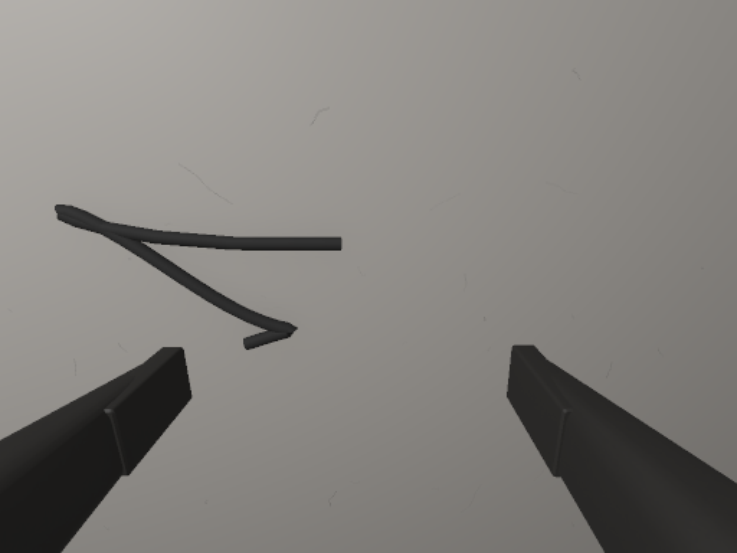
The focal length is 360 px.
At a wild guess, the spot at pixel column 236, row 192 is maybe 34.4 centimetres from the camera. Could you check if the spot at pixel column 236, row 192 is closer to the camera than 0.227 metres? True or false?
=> True
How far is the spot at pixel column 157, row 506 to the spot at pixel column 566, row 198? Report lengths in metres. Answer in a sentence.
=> Taking depth into account, the spot at pixel column 157, row 506 and the spot at pixel column 566, row 198 are 0.294 metres apart.
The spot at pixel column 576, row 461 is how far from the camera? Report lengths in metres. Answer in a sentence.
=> The spot at pixel column 576, row 461 has a depth from the camera of 0.079 metres.
